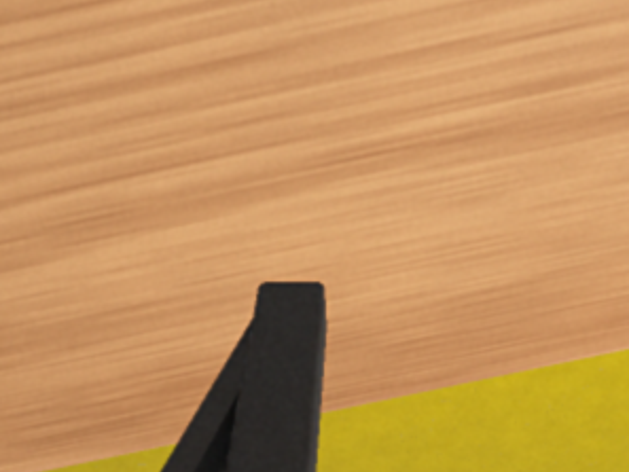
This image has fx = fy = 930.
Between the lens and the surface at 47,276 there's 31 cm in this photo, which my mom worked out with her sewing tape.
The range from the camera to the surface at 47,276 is 31 cm.
